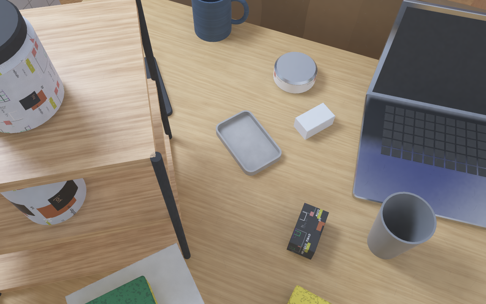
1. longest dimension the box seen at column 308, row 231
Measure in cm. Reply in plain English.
The longest visible dimension of the box seen at column 308, row 231 is 7.9 cm.
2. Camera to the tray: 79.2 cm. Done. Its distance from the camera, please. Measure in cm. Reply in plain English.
The camera sees the tray at a depth of 79.2 cm.
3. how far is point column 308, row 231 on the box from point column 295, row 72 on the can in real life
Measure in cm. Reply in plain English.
A string stretched from point column 295, row 72 on the can to point column 308, row 231 on the box would measure 32.2 cm.
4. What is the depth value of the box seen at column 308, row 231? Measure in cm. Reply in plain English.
The scene depth at the box seen at column 308, row 231 is 67.1 cm.
